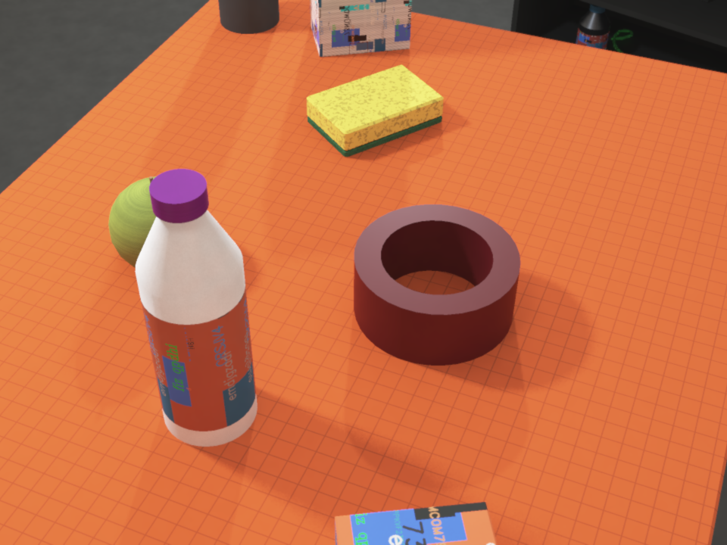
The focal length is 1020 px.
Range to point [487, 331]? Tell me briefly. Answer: The camera depth at point [487, 331] is 676mm.
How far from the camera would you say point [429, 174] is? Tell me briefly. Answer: The camera depth at point [429, 174] is 839mm.
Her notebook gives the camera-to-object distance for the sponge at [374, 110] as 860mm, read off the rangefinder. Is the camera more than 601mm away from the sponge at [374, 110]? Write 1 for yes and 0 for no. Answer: 1
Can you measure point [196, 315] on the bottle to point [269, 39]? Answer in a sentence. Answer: Taking depth into account, point [196, 315] on the bottle and point [269, 39] are 509mm apart.
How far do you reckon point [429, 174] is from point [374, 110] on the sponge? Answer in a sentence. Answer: The vector from point [374, 110] on the sponge to point [429, 174] has a length of 76mm.
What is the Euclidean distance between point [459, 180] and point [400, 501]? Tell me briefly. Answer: Measured point to point, point [459, 180] and point [400, 501] are 316mm apart.
